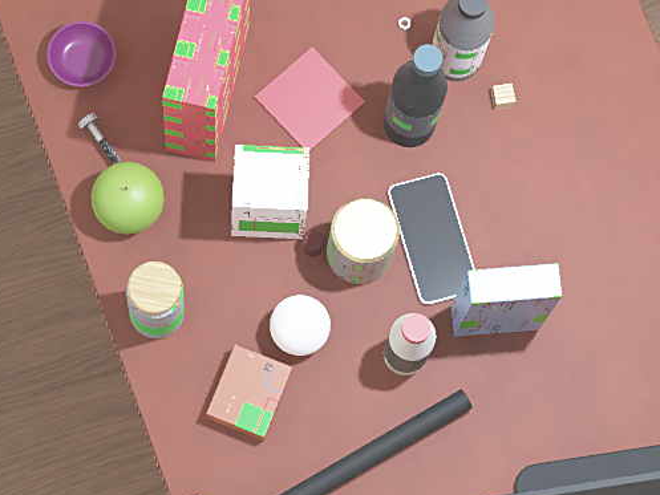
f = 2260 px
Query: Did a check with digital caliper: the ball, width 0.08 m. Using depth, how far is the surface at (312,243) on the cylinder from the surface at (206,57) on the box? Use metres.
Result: 0.32 m
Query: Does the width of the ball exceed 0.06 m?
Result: yes
